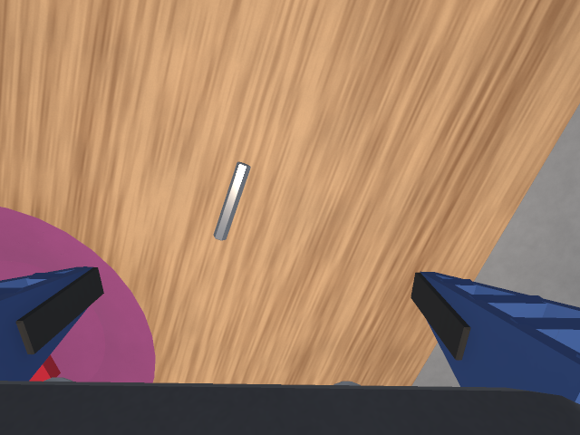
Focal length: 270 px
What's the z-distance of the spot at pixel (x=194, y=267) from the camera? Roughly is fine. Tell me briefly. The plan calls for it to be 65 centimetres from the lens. Around 19 centimetres.
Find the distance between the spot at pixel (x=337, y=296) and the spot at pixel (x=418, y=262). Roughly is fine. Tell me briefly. Somewhere around 6 centimetres.
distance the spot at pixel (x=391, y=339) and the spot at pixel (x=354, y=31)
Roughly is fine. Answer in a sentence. I'd say 21 centimetres.
